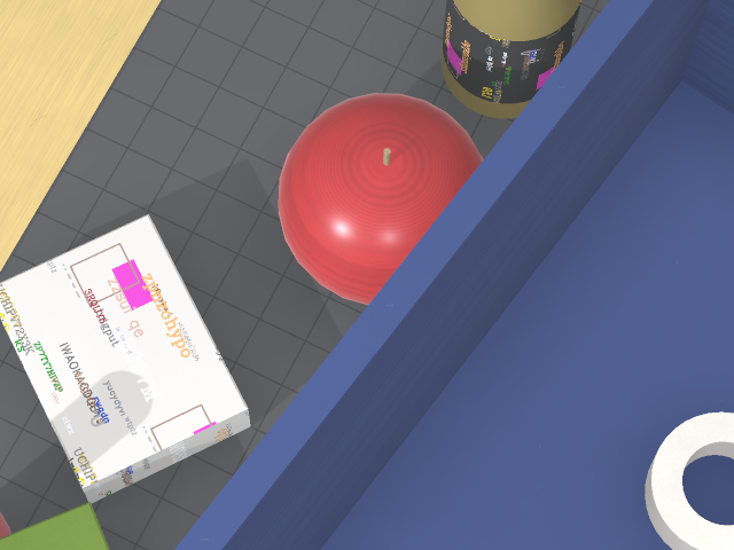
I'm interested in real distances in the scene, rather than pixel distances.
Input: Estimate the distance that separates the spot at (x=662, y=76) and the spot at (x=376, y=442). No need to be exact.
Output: 0.18 metres.
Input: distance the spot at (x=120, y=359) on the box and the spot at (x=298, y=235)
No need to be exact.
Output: 0.08 metres.
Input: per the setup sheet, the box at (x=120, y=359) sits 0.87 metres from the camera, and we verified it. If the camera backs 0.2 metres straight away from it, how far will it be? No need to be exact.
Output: 1.07 metres.
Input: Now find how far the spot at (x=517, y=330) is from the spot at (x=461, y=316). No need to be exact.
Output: 0.08 metres.
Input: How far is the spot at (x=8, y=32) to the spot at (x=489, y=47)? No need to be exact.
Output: 0.86 metres.
